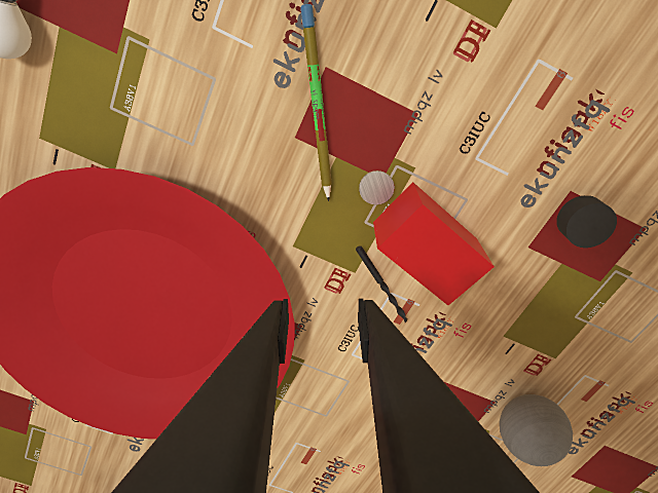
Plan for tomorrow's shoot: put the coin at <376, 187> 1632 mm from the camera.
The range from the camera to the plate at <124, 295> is 365 mm.
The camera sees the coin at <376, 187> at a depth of 321 mm.
